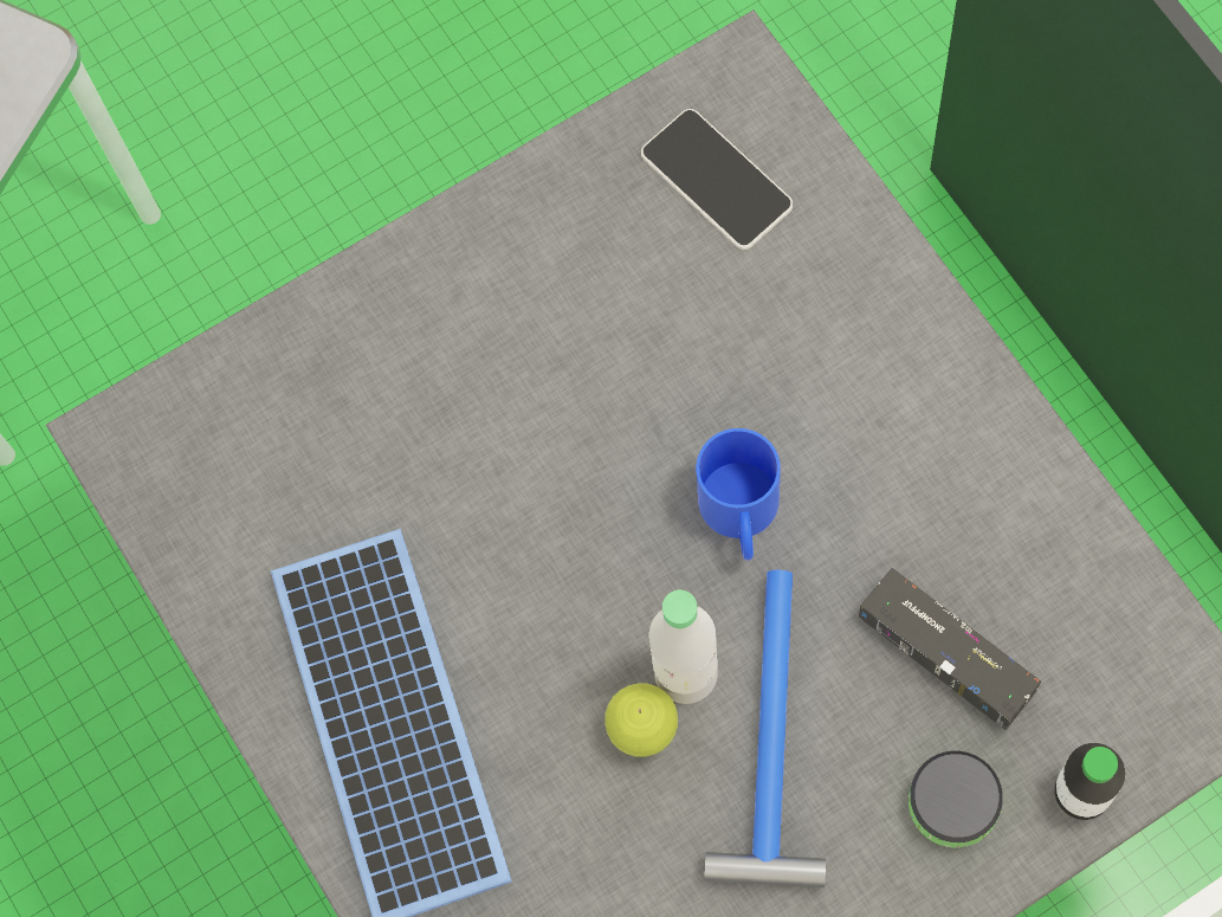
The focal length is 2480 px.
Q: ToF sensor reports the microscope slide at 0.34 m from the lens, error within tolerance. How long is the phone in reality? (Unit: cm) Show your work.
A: Distance from the camera ~ 251.7 cm
Endpoints: (664, 129), (770, 228)
Size in pixels = sqrt((770 - 664)**2 + (228 - 129)**2) = 145 px
Actual size = distance from the camera * size in pixels / focal length = 251.7 * 145 / 2480 = 14.7 cm
